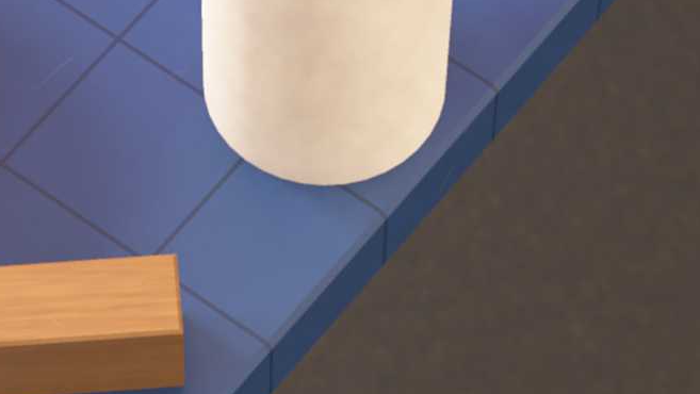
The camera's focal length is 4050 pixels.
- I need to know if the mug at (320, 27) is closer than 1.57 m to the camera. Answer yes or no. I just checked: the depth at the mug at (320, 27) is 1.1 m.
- Yes.
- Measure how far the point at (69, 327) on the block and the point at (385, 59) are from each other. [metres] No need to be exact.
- ~0.11 m.
